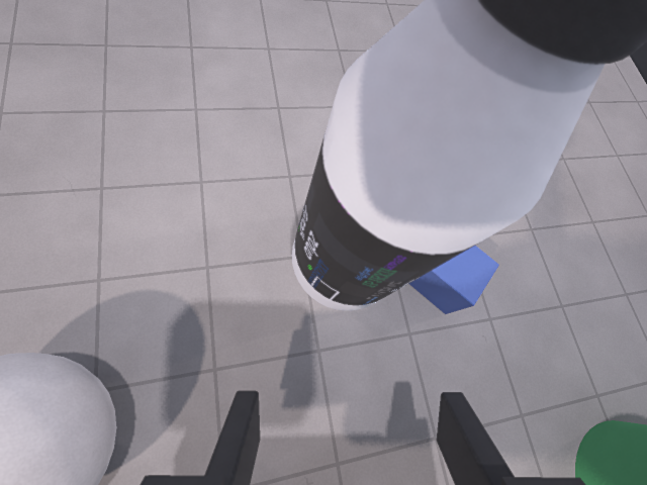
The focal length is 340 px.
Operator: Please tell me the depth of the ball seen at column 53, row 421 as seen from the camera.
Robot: roughly 0.093 m
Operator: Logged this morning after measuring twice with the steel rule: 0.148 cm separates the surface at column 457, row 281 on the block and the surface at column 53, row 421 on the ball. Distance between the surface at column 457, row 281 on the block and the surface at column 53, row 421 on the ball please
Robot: 0.148 cm can't be right. It looks like about 0.148 m.
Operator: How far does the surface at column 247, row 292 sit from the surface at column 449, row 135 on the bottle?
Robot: roughly 0.123 m
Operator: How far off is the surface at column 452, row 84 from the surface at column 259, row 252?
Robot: roughly 0.127 m
